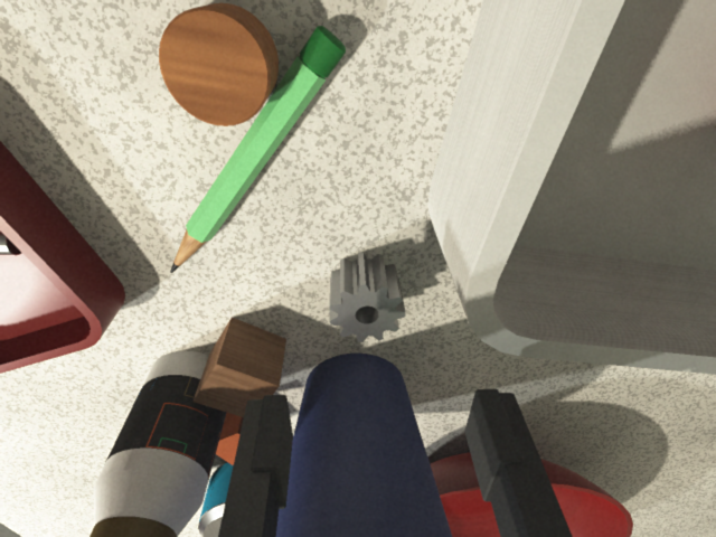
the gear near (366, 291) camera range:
15.6 centimeters
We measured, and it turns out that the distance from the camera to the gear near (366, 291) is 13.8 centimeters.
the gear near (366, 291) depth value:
13.8 centimeters
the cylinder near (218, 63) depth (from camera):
9.8 centimeters
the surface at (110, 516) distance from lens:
13.1 centimeters
